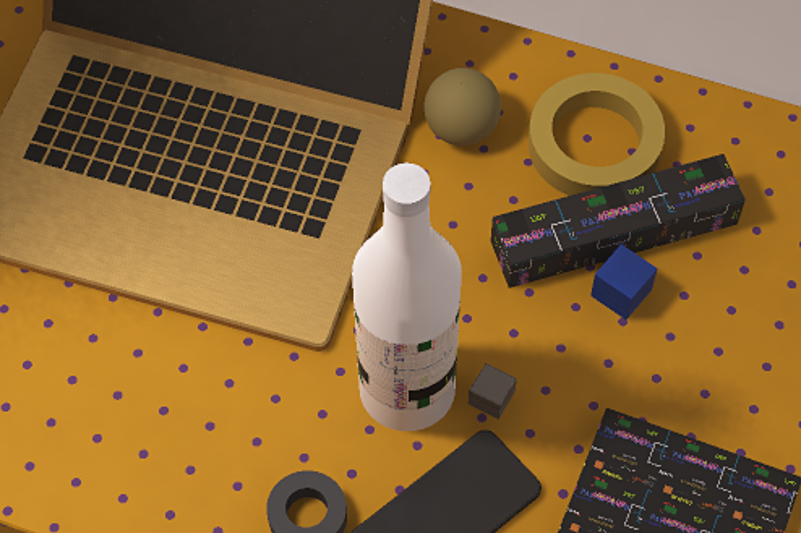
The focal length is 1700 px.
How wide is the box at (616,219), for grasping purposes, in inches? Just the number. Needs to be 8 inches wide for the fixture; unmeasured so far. 2.1
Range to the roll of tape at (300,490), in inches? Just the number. 50.9
